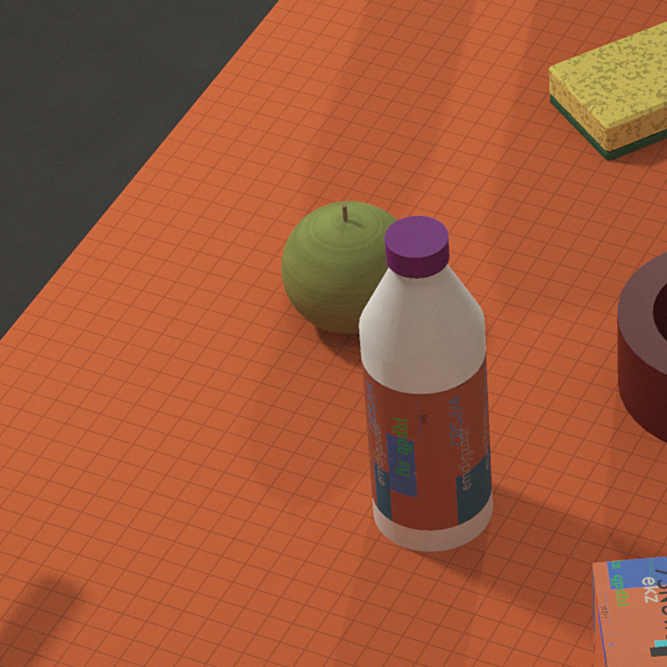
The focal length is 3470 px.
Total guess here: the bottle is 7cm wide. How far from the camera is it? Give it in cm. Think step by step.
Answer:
Real size ~ 5.9 cm
Opposite edges: (363, 386), (486, 380)
Apparent size = sqrt((486 - 363)**2 + (386 - 380)**2) = 123 px
Depth = focal length * real size / apparent size = 3470 * 5.9 / 123 = 166.4 cm
